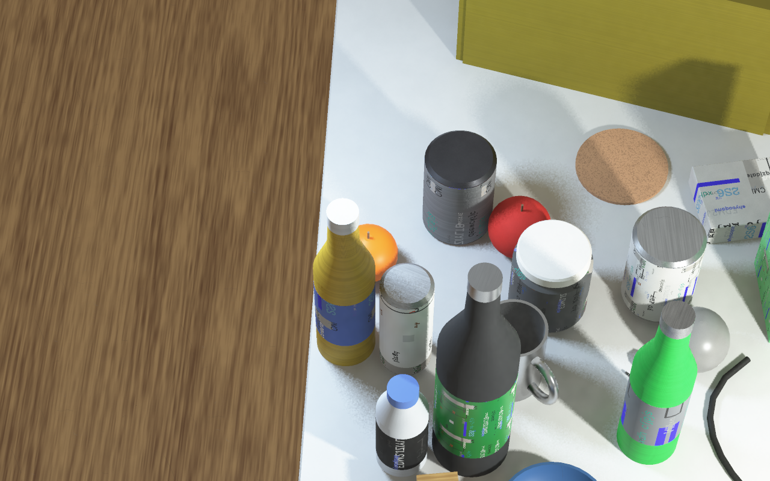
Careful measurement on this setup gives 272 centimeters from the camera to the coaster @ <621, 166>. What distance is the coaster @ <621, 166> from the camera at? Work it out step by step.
Depth: about 272.0 cm, as given
Answer: 272.0 cm
